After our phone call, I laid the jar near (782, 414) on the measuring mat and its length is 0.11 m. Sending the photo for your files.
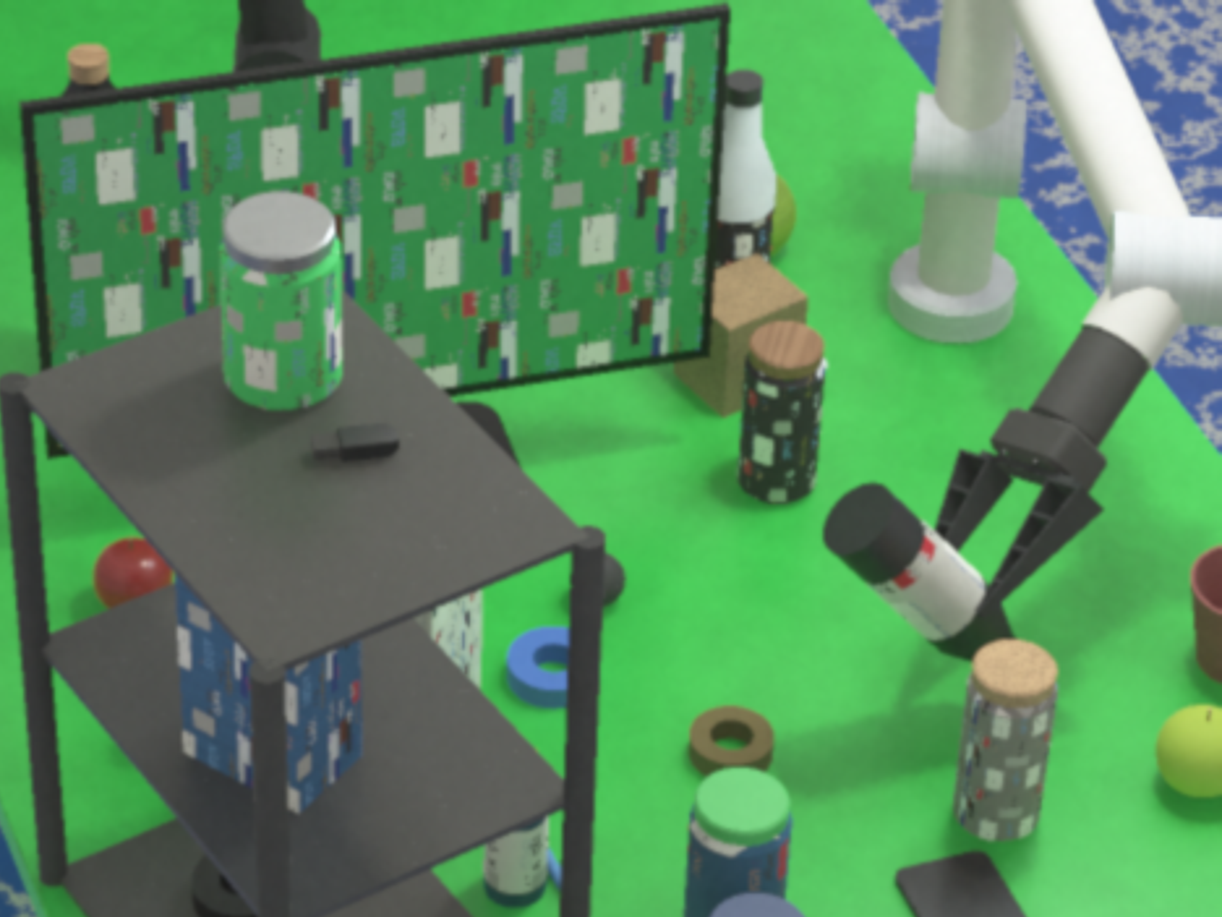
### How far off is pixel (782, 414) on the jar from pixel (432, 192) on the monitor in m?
0.25

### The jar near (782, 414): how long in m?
0.11

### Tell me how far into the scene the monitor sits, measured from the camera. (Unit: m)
2.33

